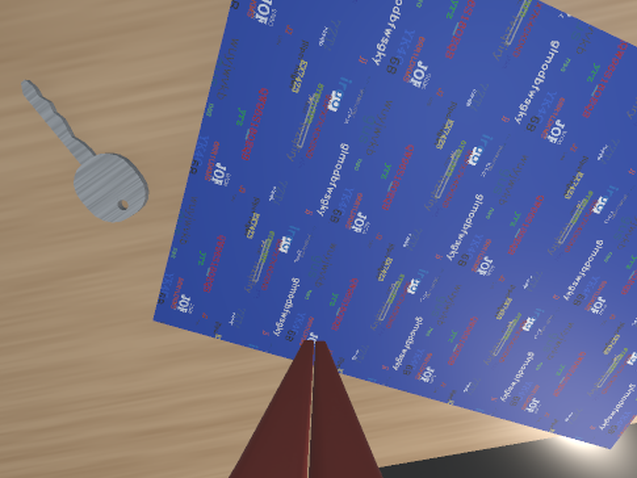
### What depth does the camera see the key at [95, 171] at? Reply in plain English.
The range from the camera to the key at [95, 171] is 13.8 centimetres.

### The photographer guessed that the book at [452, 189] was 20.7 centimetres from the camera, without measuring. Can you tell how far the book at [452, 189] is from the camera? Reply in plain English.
The range from the camera to the book at [452, 189] is 13.2 centimetres.

